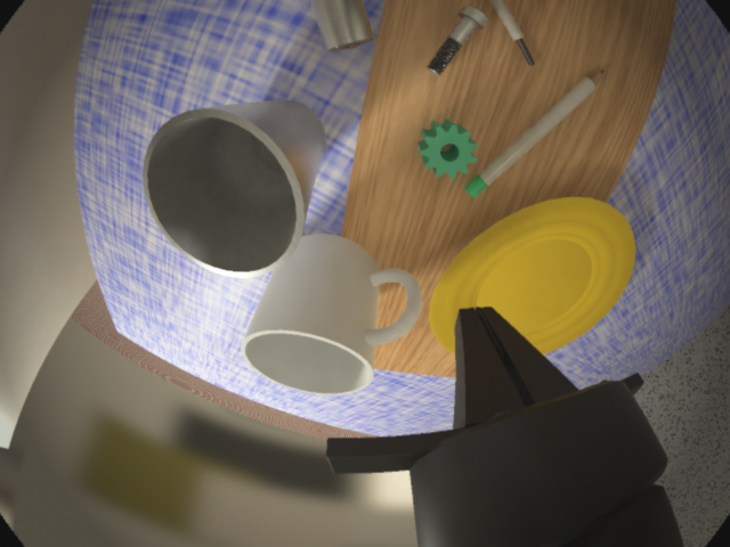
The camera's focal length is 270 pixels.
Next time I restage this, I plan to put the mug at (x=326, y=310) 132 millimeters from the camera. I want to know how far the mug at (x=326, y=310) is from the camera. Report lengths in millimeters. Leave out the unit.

155

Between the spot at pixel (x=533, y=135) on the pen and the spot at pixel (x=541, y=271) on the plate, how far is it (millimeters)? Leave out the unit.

127

